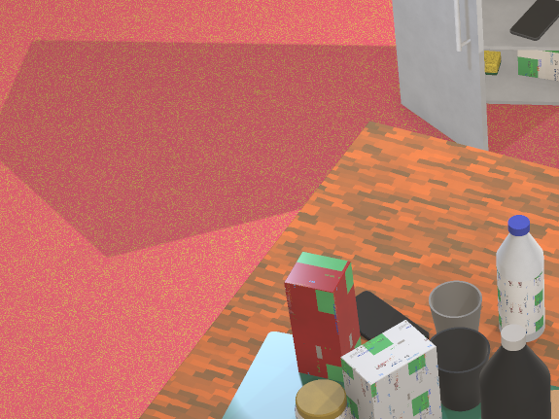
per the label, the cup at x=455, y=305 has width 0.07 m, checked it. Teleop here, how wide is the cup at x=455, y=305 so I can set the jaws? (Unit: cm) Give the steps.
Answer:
Physical size = 7.0 cm (given)
Answer: 7.0 cm
